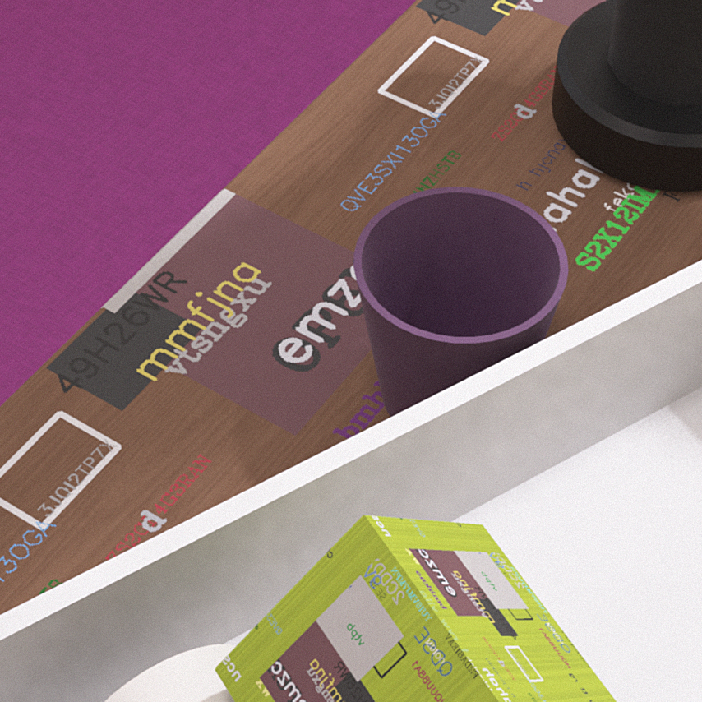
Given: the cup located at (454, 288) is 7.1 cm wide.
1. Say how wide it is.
7.1 cm
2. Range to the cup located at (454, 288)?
approx. 64.8 cm
